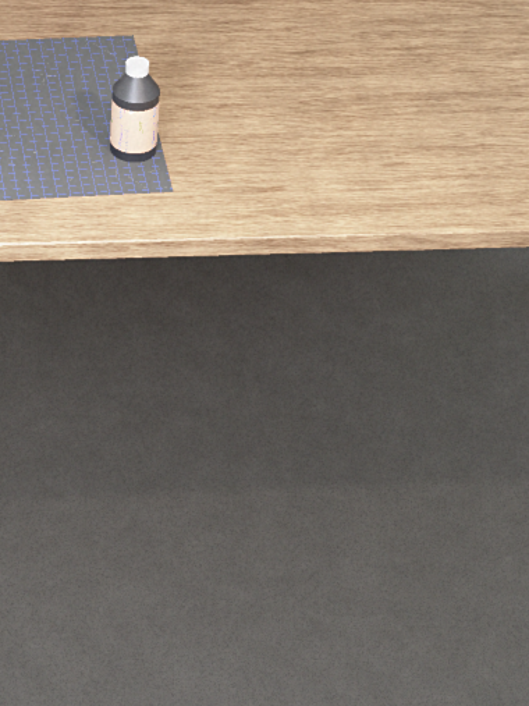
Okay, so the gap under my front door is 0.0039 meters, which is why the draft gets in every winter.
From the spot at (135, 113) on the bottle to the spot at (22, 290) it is 1.06 meters.
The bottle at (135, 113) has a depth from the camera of 3.21 meters.
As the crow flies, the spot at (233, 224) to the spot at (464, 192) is 0.32 meters.
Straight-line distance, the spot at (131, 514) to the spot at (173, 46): 0.77 meters.
